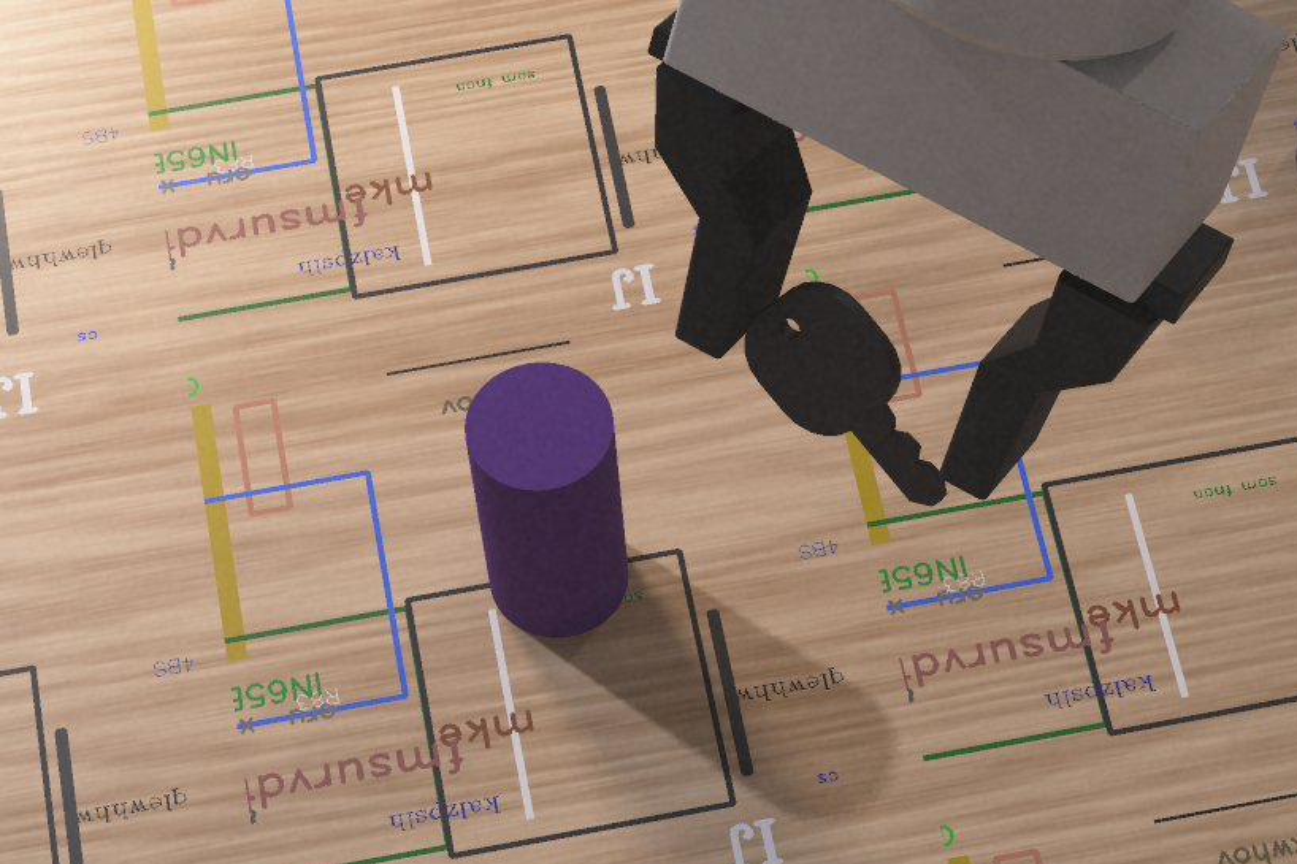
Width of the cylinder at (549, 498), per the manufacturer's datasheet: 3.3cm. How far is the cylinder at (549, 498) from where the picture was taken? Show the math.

Actual span = 3.3 cm (your figure)
Endpoints: (478, 507), (619, 493)
Span in pixels = √((619 - 478)² + (507 - 493)²) = 142 px
Focal length ≈ 3880 px
Depth = focal length × actual span / span in pixels = 3880 × 3.3 / 142 = 90.2 cm
